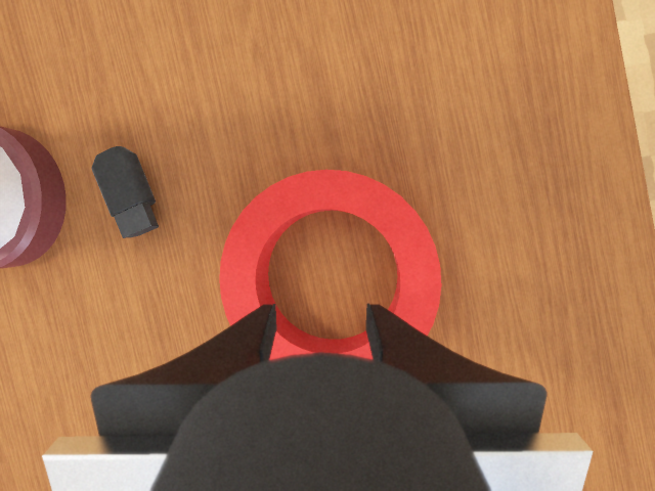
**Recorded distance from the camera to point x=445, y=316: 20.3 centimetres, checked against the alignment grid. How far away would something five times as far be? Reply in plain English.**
Going by the figure you gave, it's 101.5 centimetres.

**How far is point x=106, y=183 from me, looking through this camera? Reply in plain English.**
20.7 centimetres.

